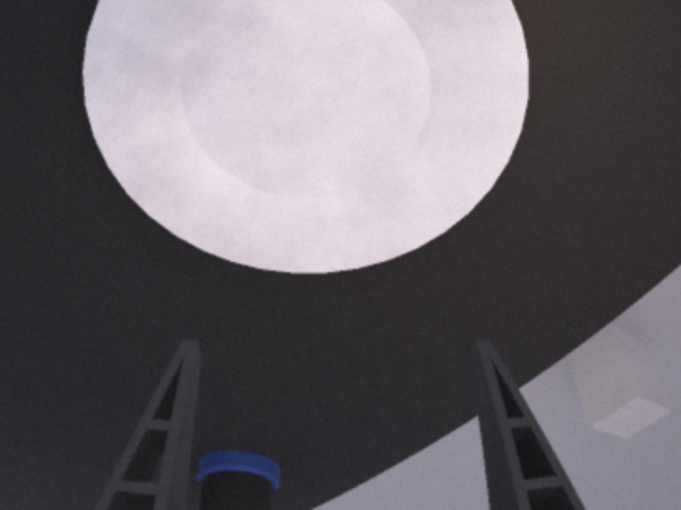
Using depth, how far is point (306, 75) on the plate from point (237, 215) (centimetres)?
9.1 cm
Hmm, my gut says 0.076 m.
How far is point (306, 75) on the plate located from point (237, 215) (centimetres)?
9.1 cm
